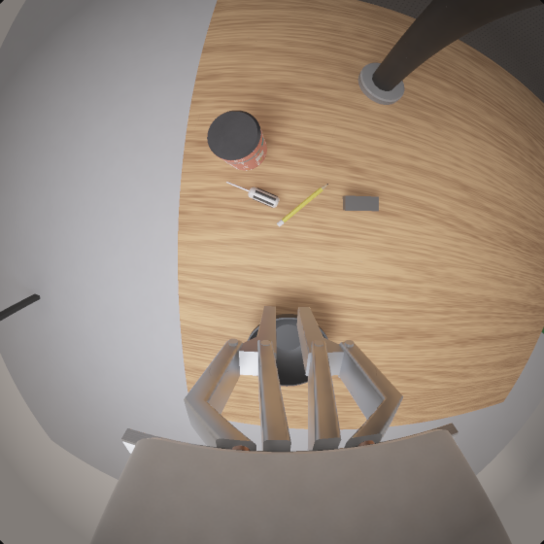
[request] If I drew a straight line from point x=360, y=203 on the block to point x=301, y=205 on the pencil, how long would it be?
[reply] Roughly 4 inches
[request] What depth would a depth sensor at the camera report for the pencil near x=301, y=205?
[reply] Roughly 16 inches
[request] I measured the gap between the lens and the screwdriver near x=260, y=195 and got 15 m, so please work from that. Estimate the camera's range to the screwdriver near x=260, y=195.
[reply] 15 m can't be right. It looks like about 15 inches.
